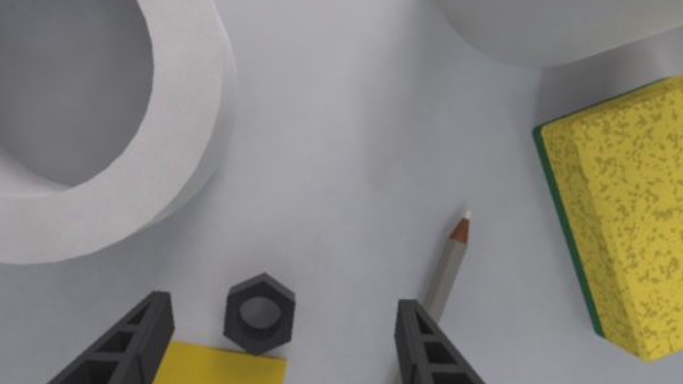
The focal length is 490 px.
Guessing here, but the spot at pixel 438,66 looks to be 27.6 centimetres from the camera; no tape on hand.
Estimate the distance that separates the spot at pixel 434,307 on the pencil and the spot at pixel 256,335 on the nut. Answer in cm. 7 centimetres.
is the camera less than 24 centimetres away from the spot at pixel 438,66 Yep.
